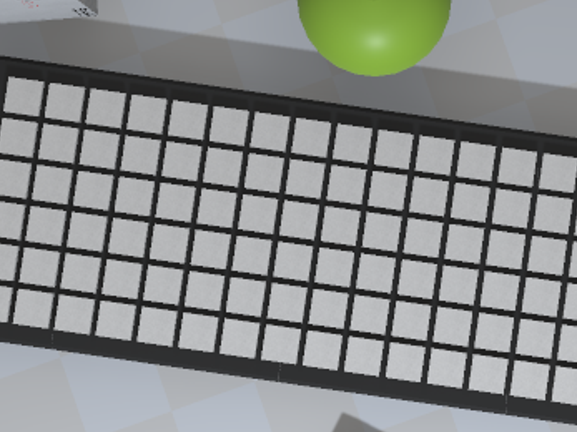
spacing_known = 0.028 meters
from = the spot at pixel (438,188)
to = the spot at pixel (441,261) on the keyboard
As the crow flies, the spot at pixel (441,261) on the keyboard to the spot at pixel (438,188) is 0.028 meters.
